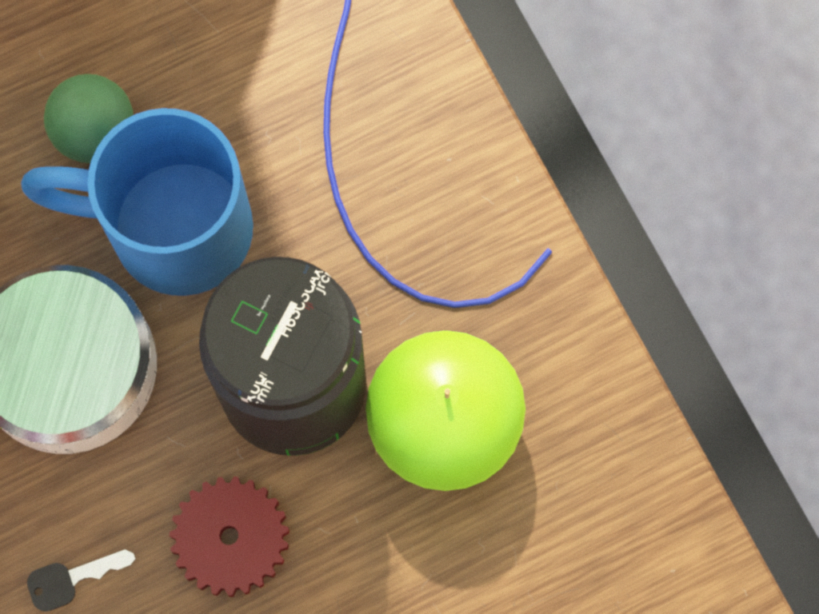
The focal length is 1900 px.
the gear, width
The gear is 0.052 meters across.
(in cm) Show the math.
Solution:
Real size ≈ 5.2 cm, as given
There's nothing to calculate: the width is 5.2 cm.
